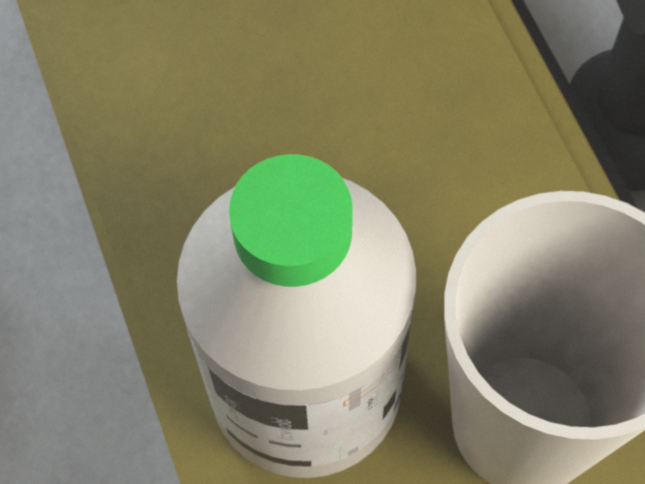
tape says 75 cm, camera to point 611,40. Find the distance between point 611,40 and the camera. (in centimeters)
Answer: It's 75 cm, as stated.
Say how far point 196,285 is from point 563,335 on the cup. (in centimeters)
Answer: It comes to 15 cm.
